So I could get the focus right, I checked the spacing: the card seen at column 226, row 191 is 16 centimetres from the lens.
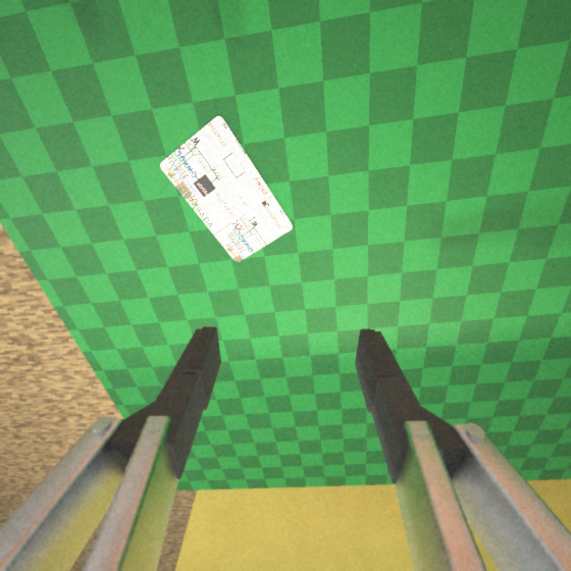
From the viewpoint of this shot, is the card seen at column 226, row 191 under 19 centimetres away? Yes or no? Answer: yes
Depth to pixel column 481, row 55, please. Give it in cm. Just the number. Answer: 13
